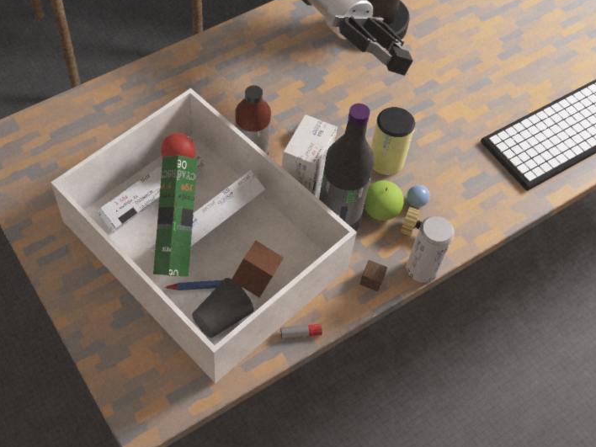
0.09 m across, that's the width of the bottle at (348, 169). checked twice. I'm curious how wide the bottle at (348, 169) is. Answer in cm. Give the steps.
True size ≈ 9.0 cm, as given
Answer: 9.0 cm
